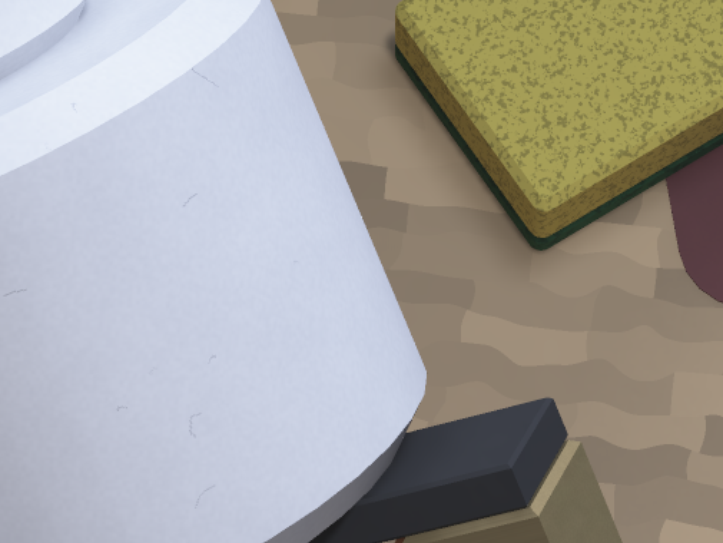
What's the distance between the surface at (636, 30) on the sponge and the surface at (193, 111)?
17 inches
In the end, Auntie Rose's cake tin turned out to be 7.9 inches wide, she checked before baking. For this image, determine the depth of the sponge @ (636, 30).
34.6 inches
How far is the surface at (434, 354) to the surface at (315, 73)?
2.9 inches
